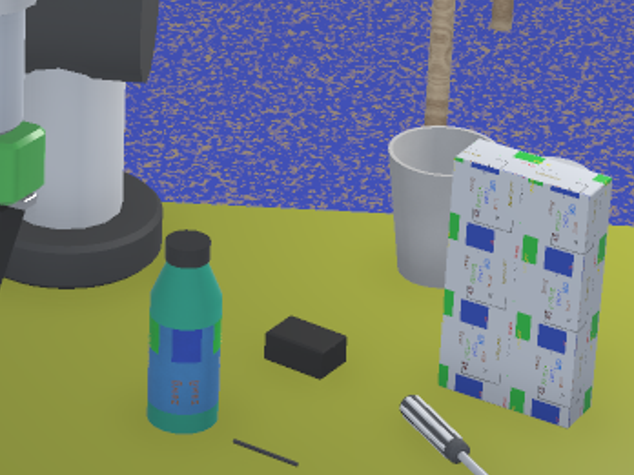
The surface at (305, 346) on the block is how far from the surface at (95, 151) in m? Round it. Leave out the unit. 0.2
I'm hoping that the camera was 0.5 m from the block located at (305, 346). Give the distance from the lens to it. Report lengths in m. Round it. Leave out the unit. 2.3
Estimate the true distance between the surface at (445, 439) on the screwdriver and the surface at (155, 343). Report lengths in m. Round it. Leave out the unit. 0.2
